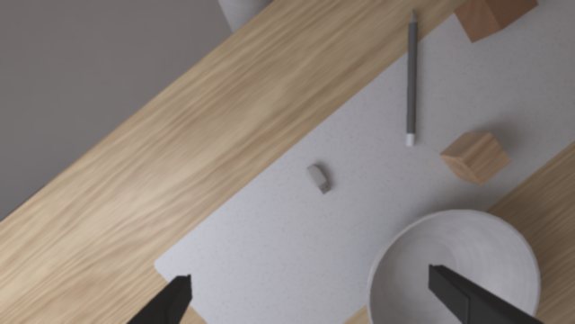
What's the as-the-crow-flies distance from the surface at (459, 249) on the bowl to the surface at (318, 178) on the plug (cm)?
~19.2 cm
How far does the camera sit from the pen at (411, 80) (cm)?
~30.6 cm
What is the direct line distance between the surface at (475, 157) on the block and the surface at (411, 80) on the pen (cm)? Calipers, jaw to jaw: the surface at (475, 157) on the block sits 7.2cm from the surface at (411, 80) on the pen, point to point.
7.2 cm
